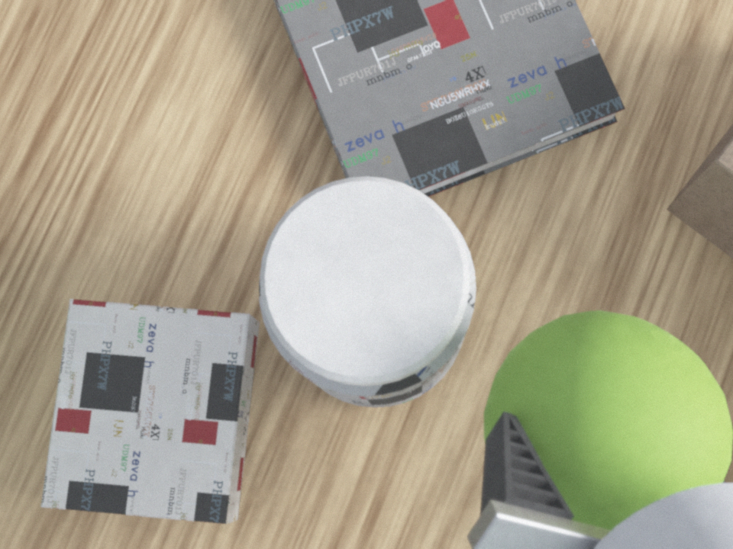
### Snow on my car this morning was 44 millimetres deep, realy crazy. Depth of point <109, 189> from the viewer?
around 473 millimetres

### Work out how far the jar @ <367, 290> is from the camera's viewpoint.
around 349 millimetres

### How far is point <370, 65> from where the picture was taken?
around 458 millimetres

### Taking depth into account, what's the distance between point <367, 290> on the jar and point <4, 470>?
around 201 millimetres

